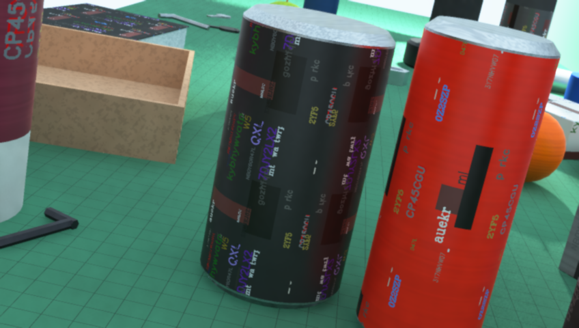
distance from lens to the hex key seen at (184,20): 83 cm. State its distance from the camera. 83 cm.
